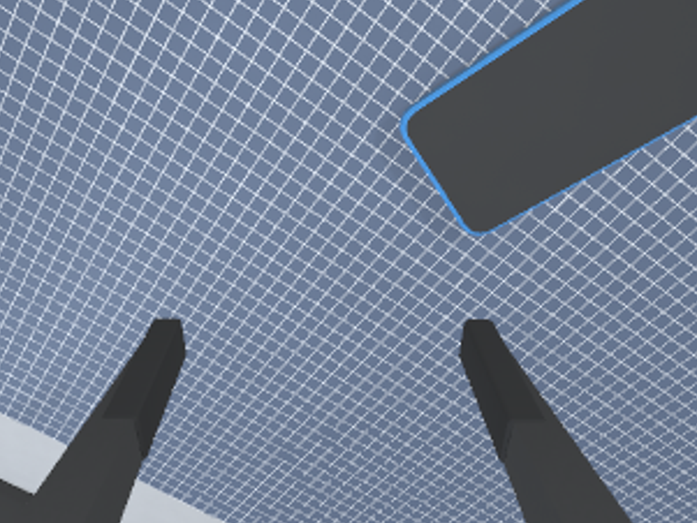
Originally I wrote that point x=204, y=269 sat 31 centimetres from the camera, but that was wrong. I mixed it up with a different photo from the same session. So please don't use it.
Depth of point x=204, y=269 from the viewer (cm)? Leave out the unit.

22.9

